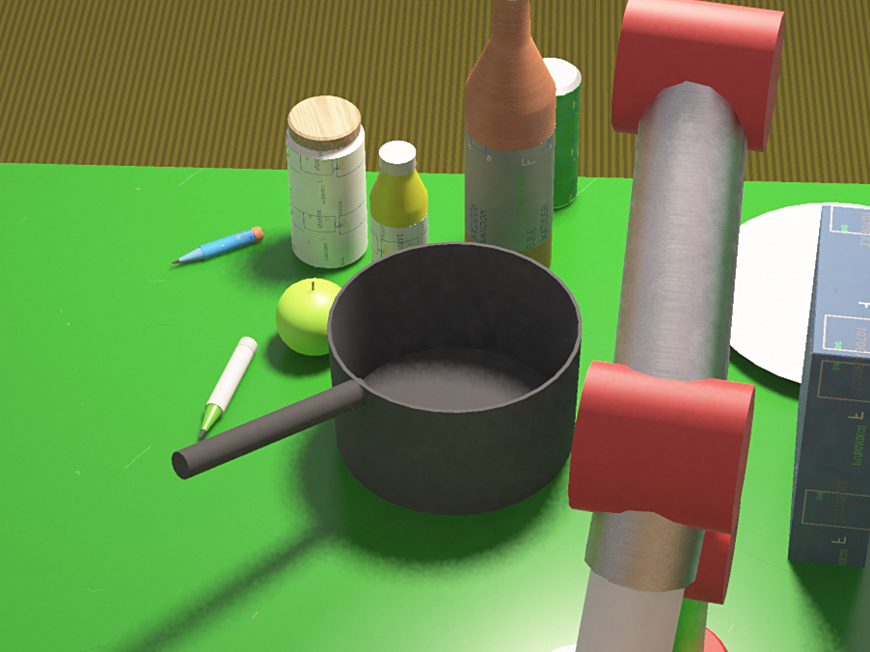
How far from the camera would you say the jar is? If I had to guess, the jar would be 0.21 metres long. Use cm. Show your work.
Real size: about 15.3 cm
Edges: (323, 95), (330, 268)
Apparent size = sqrt((330 - 323)^2 + (268 - 95)^2) = 173 px
Focal length: about 2590 px
Depth = focal length * real size / apparent size = 2590 * 15.3 / 173 = 229.1 cm
